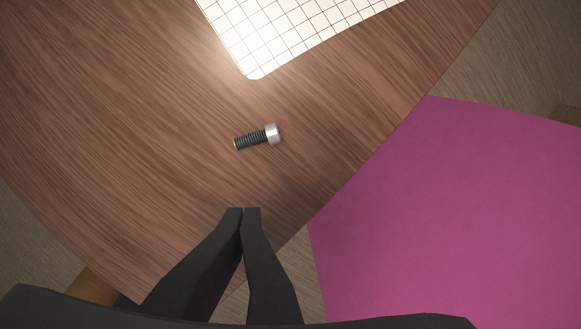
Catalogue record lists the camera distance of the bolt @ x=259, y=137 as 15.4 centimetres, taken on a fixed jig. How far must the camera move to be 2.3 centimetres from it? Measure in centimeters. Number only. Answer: 13.1
